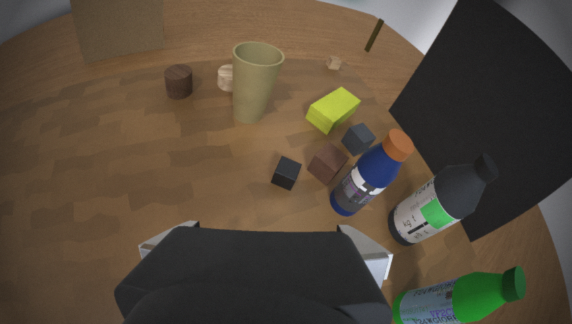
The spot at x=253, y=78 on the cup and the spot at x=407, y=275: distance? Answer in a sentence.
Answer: The spot at x=253, y=78 on the cup and the spot at x=407, y=275 are 0.321 m apart.
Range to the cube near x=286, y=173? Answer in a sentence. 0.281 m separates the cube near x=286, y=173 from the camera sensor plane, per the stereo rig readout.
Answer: The distance from the camera to the cube near x=286, y=173 is 0.281 m.
